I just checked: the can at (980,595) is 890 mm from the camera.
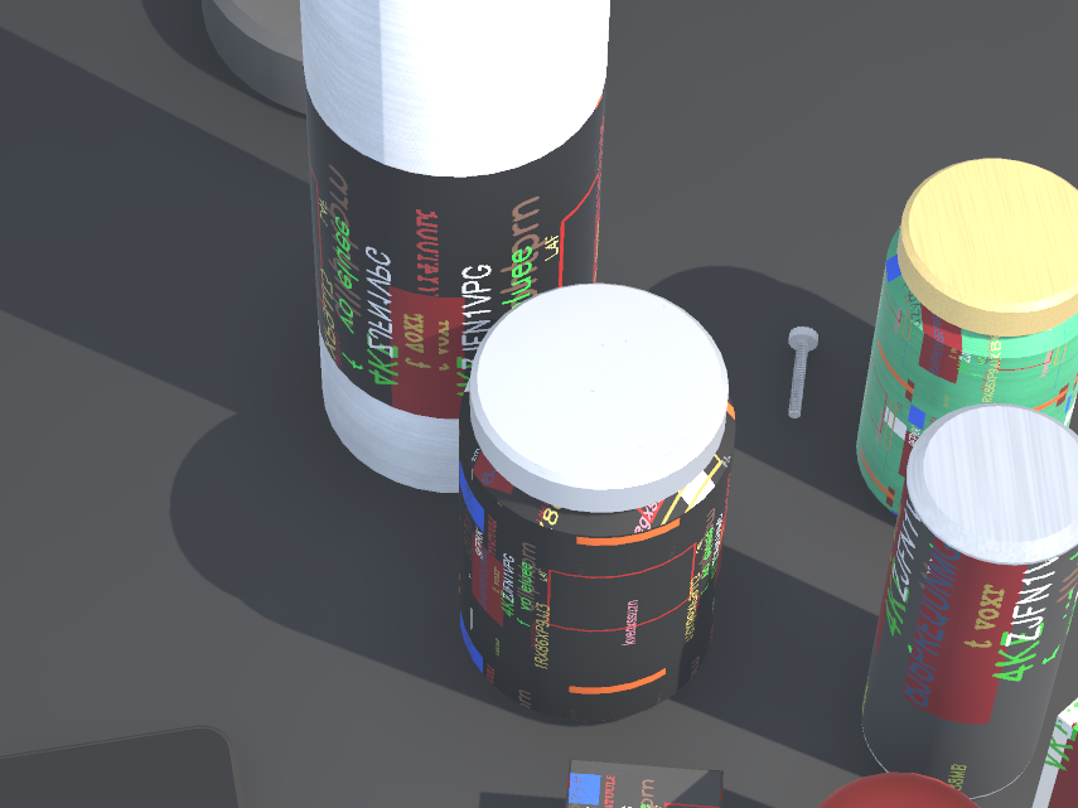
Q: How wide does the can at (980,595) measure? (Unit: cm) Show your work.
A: Distance from the camera ≈ 89.0 cm (from the question)
Endpoints: (886, 572), (1069, 622)
Size in pixels = sqrt((1069 - 886)^2 + (622 - 572)^2) = 190 px
Focal length ≈ 3200 px
True size = distance from the camera * size in pixels / focal length = 89.0 * 190 / 3200 = 5.3 cm
